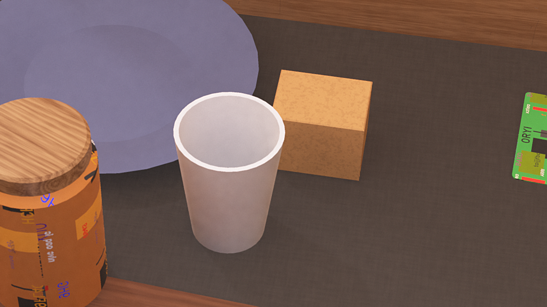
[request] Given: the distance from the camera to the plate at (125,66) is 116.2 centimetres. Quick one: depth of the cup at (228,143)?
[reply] about 103.2 centimetres
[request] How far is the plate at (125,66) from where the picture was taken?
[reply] 116.2 centimetres
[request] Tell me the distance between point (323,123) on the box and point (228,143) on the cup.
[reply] about 7.3 centimetres
